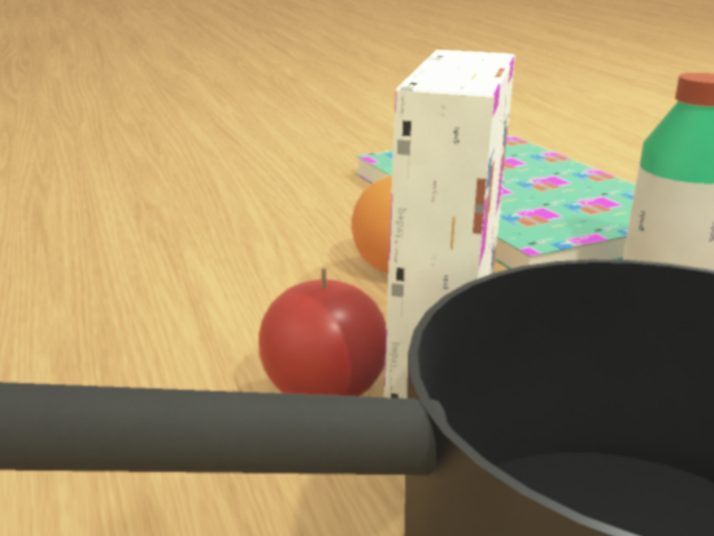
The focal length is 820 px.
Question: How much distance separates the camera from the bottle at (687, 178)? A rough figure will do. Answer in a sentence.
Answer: It's roughly 0.47 m from the lens.

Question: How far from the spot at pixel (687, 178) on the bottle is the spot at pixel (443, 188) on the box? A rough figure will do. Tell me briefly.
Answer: Roughly 0.22 m.

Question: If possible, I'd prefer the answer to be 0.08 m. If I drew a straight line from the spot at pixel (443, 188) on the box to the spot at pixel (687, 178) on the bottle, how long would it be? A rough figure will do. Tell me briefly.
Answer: About 0.22 m apart.

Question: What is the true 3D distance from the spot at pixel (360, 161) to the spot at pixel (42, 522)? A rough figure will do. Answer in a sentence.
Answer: It's about 0.47 m.

